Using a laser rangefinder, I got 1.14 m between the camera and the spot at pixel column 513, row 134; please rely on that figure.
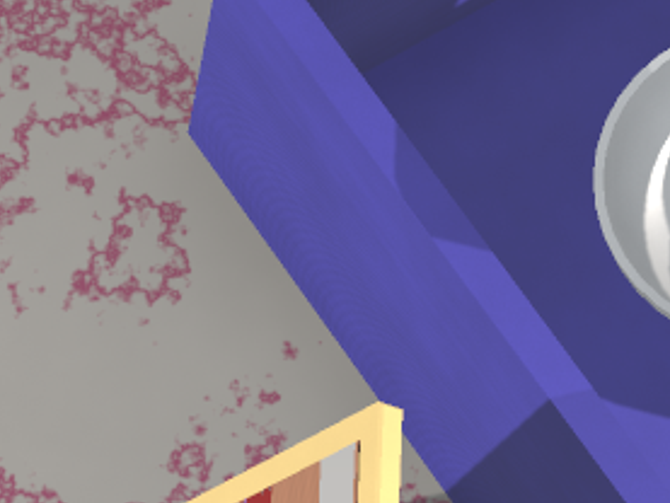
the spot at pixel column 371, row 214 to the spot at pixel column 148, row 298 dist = 0.1 m
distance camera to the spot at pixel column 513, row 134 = 1.14 m
